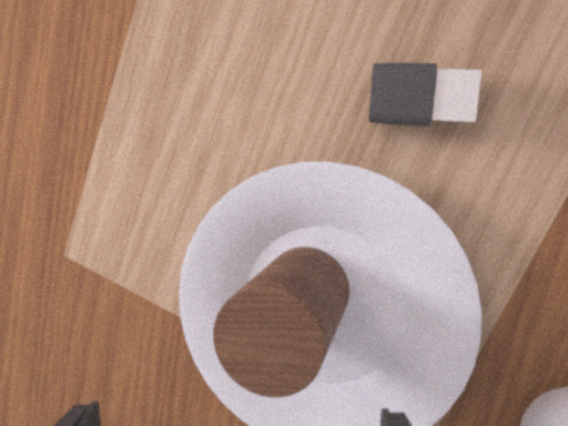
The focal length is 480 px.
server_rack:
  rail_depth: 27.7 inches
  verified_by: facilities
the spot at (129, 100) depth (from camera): 10.2 inches.
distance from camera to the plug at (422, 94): 8 inches.
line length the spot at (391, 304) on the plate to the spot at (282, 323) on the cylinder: 3 inches.
